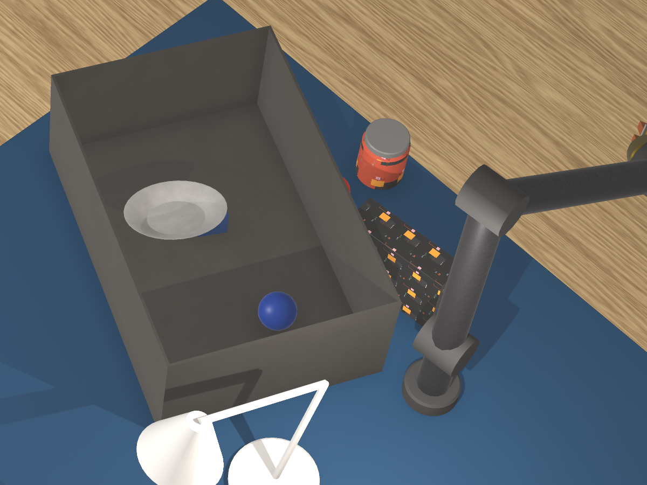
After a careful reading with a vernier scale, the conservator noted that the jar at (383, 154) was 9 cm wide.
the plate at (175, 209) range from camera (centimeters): 376
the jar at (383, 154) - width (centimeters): 9
